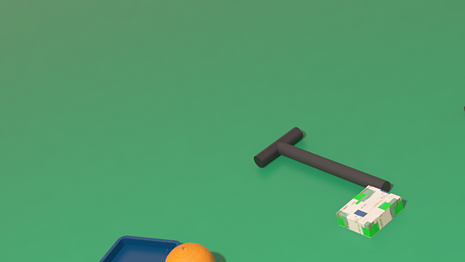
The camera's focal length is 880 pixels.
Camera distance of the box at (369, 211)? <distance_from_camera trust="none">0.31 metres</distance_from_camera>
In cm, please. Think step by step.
True span: about 9.3 cm
Edges: (349, 229), (390, 193)
Apparent span = sqrt((390 - 349)^2 + (229 - 193)^2) = 55 px
Depth = focal length * true span / apparent span = 880 * 9.3 / 55 = 148.8 cm
